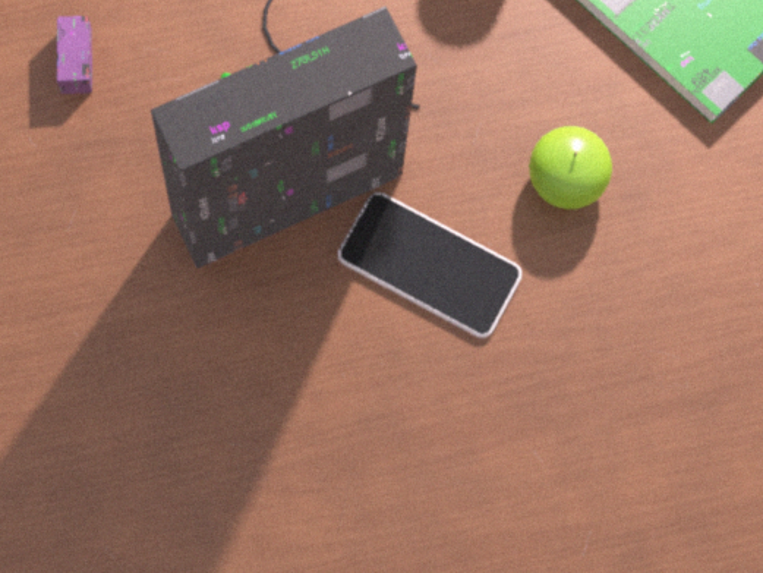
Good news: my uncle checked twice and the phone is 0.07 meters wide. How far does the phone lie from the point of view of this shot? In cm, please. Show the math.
Physical span ≈ 7.0 cm (your figure)
Endpoints: (410, 299), (448, 229)
Span in pixels = √((448 - 410)² + (299 - 229)²) = 80 px
Focal length ≈ 2150 px
Depth = focal length · physical span / span in pixels = 2150 · 7.0 / 80 = 188.1 cm
